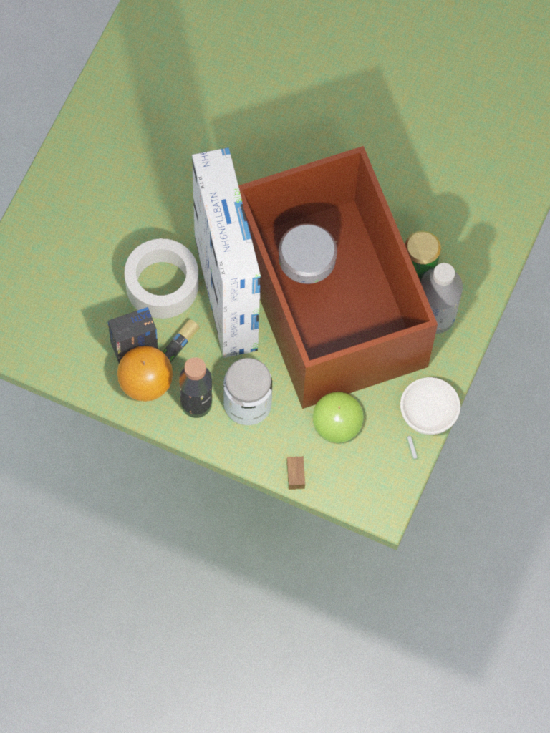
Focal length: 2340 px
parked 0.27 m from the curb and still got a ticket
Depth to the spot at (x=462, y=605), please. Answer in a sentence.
The depth of the spot at (x=462, y=605) is 4.24 m.
